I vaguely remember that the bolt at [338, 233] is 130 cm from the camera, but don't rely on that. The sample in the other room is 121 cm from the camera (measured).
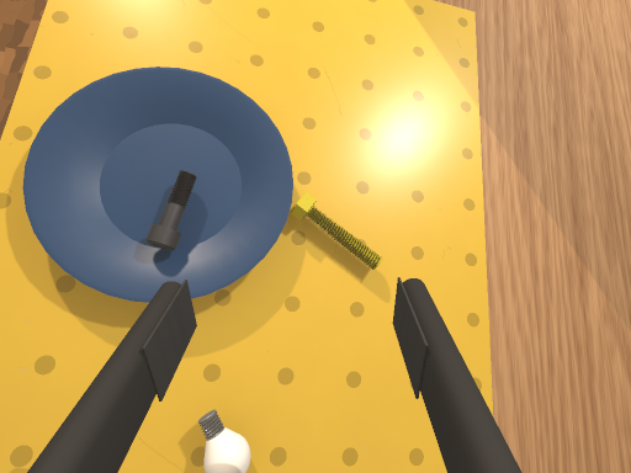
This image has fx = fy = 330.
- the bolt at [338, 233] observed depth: 25 cm.
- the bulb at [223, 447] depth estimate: 19 cm.
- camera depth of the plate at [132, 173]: 23 cm.
